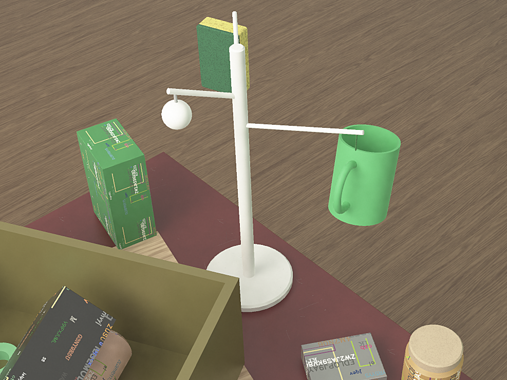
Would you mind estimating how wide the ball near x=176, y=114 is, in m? 0.034 meters
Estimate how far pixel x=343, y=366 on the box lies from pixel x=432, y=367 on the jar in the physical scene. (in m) 0.133 meters
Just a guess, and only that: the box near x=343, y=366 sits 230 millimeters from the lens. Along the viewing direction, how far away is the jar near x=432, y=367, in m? 0.991 meters
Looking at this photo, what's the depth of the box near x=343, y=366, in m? 1.074 meters
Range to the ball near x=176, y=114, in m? 0.943 meters
